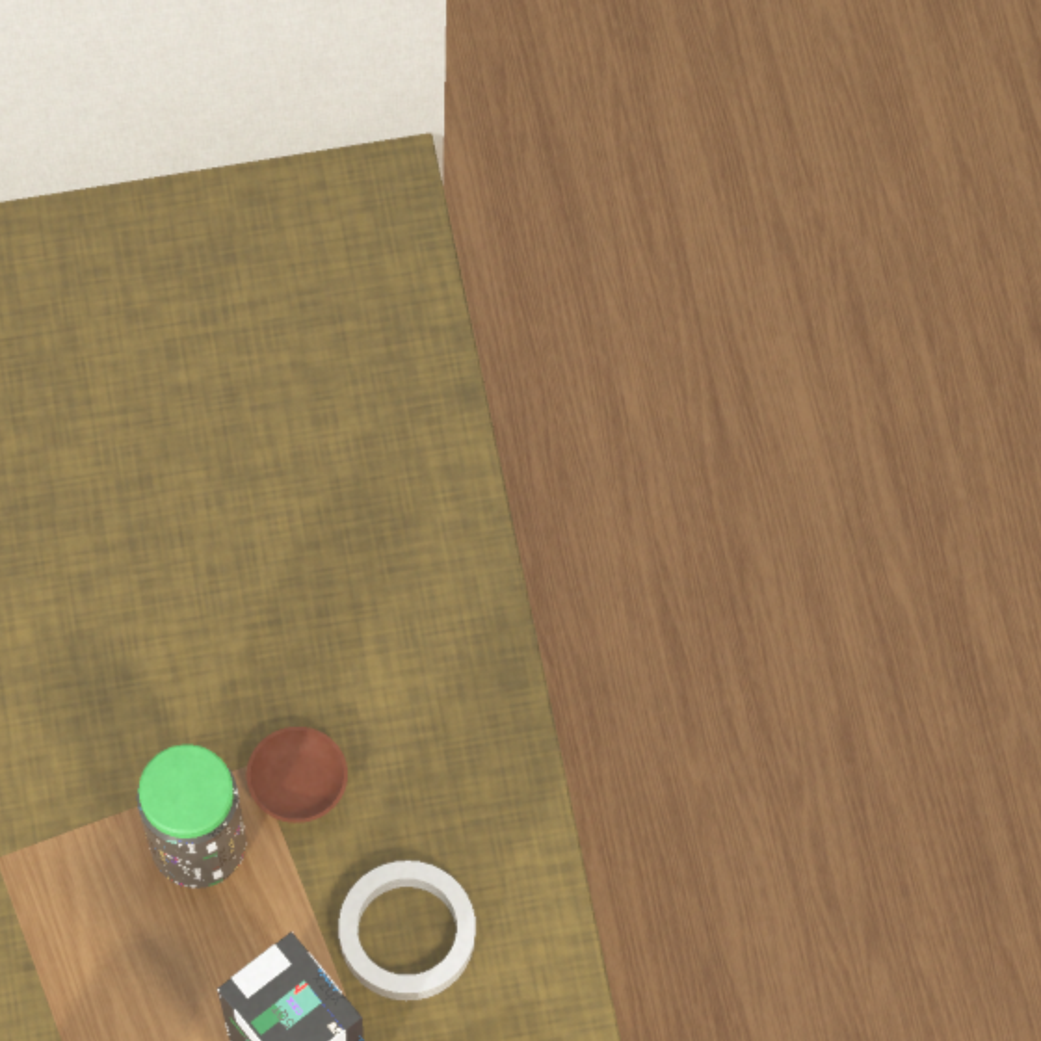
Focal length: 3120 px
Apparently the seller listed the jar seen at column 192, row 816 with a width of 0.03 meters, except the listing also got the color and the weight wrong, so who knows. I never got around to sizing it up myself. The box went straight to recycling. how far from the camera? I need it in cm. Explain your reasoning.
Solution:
True size ≈ 7.2 cm
Endpoints: (143, 828), (238, 804)
Size in pixels = √((238 - 143)² + (828 - 804)²) = 98 px
Distance from the camera = focal length · true size / size in pixels = 3120 · 7.2 / 98 = 229.2 cm
